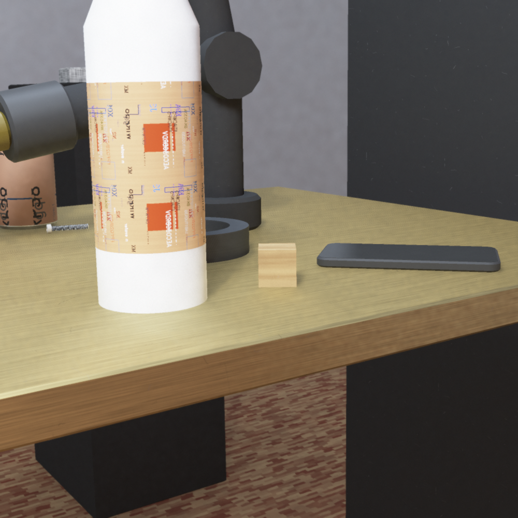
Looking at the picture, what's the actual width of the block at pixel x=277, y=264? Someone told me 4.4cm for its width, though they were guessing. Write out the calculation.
Distance: about 62.2 cm
Opposite edges: (258, 265), (296, 264)
Span in pixels = sqrt((296 - 258)^2 + (265 - 264)^2) = 38 px
Focal length: about 840 px
True span = distance * span in pixels / focal length = 62.2 * 38 / 840 = 2.8 cm
